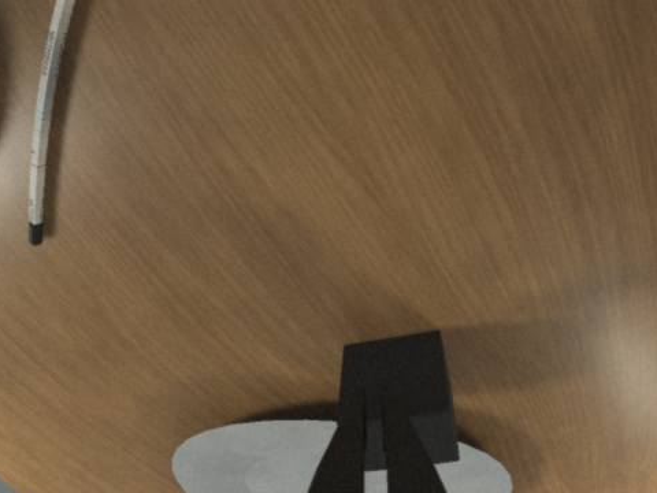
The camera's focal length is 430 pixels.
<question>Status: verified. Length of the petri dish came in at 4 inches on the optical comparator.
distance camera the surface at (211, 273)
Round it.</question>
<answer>7 inches</answer>
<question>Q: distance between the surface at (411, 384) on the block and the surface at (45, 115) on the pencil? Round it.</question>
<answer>7 inches</answer>
